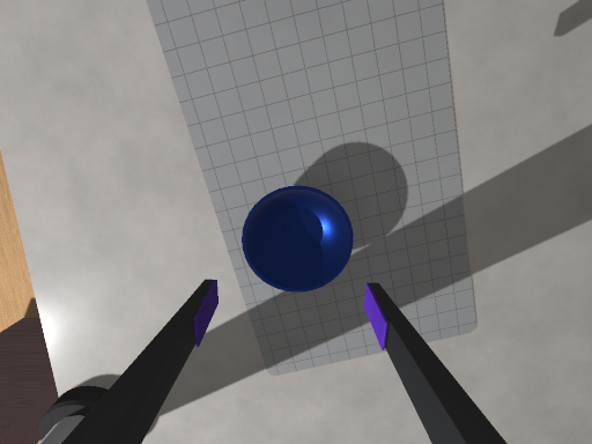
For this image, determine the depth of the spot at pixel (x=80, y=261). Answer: The spot at pixel (x=80, y=261) sits about 0.269 m away.
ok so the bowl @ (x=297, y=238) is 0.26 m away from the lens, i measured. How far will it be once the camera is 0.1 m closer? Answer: Going by the figure you gave, it's 0.16 m.
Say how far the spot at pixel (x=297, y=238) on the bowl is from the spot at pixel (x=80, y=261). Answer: Straight line: 0.205 m.
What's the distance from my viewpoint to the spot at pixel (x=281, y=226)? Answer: 0.257 m.
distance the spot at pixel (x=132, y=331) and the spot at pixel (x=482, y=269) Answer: Straight line: 0.349 m.
